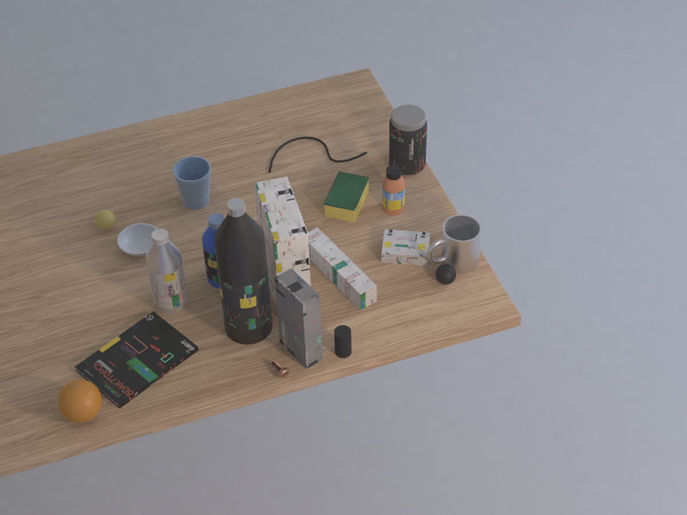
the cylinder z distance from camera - 2.36 m.
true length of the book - 0.18 m.
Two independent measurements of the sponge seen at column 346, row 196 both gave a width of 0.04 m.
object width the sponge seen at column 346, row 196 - 0.04 m.
